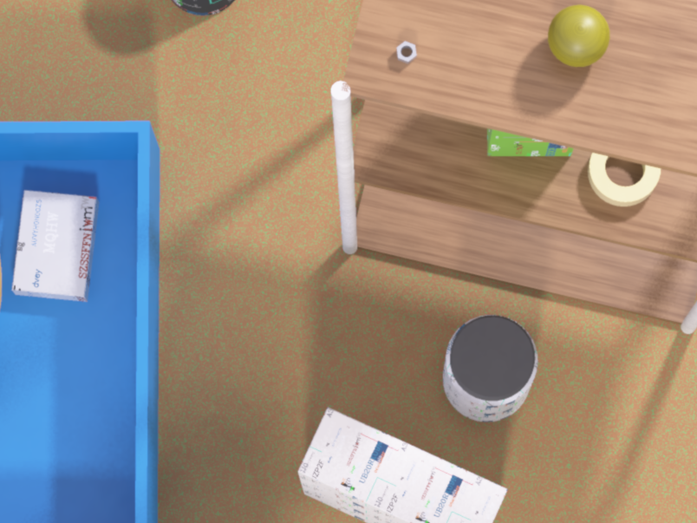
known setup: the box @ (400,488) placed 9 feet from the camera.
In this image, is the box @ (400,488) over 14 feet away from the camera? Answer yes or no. no
